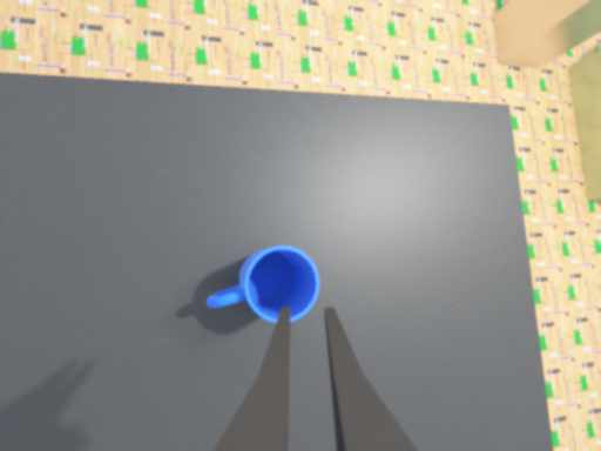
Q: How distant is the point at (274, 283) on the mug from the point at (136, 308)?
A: 15 cm
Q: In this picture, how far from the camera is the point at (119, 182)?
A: 36 cm
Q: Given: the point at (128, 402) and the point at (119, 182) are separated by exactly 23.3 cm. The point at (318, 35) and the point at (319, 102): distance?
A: 89.3 cm
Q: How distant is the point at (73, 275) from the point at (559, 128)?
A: 175.6 cm
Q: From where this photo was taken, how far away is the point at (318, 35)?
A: 115.9 cm
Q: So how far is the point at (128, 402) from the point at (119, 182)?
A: 23.3 cm
